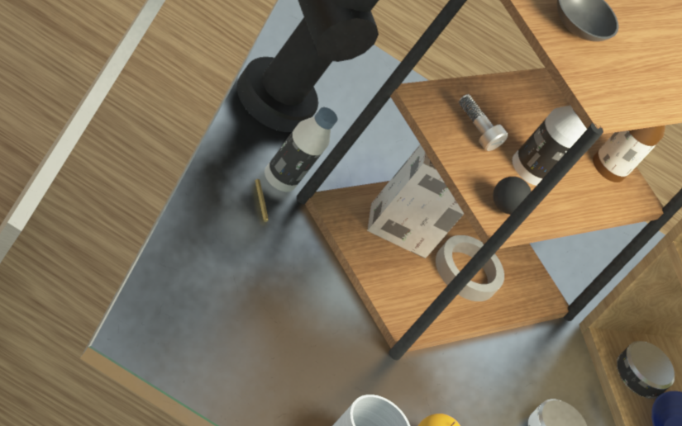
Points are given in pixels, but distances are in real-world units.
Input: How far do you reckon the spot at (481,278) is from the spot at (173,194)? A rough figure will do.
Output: roughly 0.5 metres
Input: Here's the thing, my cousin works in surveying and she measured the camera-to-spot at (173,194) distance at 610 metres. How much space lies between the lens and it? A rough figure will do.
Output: I think there's been a mix-up: it looks like 3.1 metres, not 610 metres.
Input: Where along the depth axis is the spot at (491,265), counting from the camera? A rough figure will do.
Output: roughly 3.3 metres
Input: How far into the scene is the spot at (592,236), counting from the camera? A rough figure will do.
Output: roughly 3.5 metres
